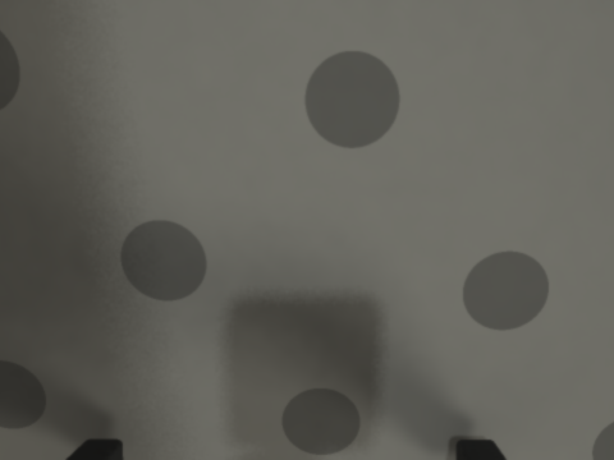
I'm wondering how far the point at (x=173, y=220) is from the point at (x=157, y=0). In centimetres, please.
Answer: 5cm
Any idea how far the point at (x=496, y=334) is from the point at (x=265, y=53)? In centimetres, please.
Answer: 9cm
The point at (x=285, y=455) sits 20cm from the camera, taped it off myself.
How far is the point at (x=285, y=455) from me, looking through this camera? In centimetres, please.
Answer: 20cm
